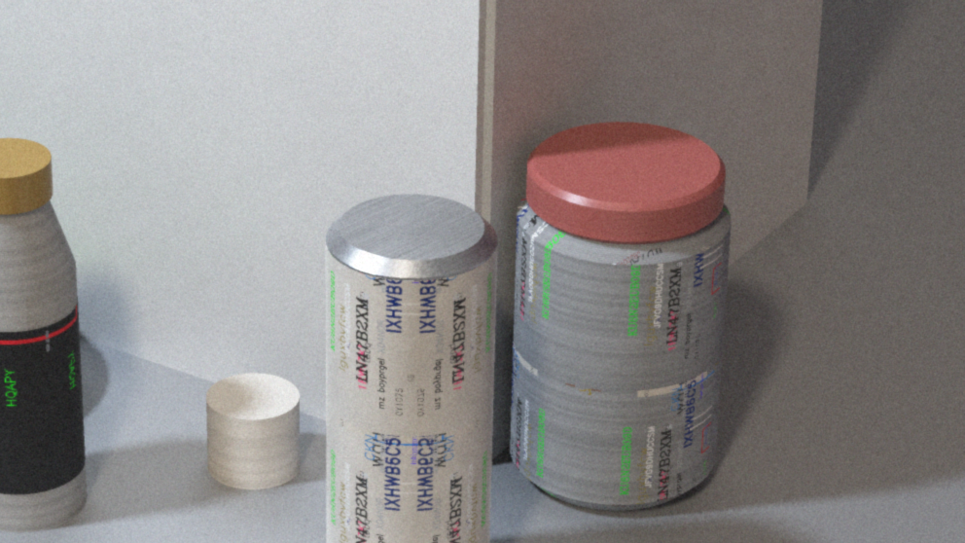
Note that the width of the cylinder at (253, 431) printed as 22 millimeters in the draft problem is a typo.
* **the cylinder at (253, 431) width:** 31 millimeters
